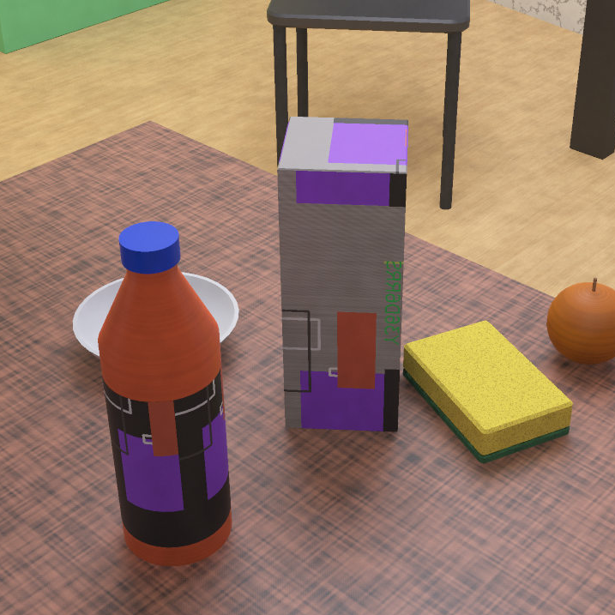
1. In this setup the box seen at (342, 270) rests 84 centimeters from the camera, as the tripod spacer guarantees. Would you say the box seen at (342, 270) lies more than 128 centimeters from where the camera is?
nope
